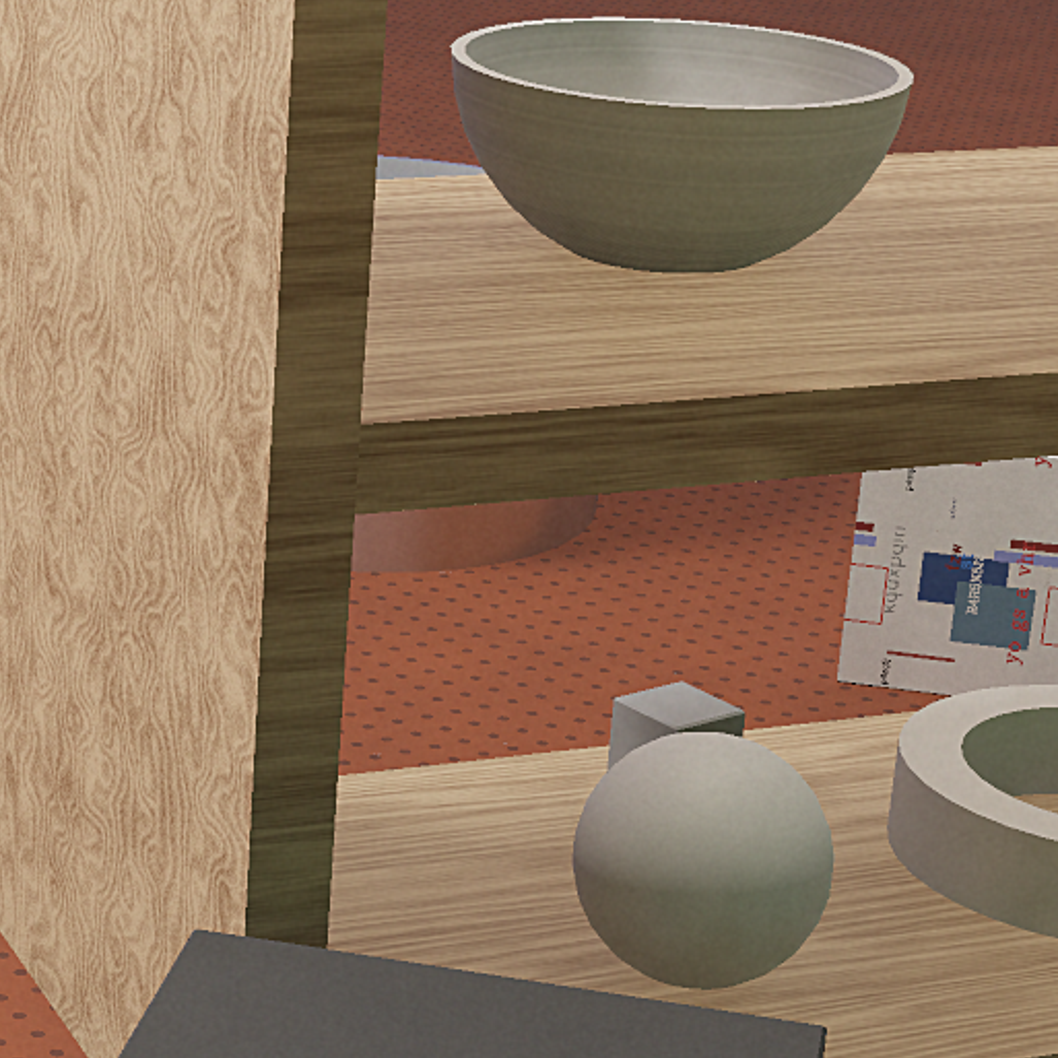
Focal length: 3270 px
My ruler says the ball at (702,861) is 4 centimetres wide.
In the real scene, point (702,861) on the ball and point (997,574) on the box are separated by 19.8 centimetres, point to point.
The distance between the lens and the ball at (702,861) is 50.6 centimetres.
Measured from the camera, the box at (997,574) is 67.4 centimetres away.
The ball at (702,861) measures 4 centimetres across.
